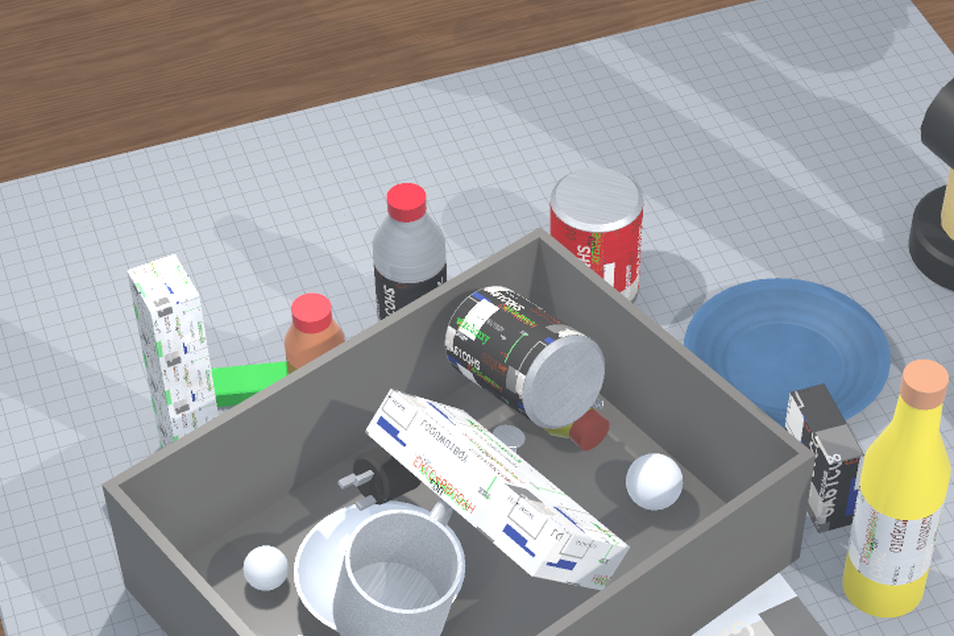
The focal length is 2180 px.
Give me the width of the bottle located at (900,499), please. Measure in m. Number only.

0.06

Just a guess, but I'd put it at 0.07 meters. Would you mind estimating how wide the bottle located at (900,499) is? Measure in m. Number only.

0.06

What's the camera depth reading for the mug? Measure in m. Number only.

1.56

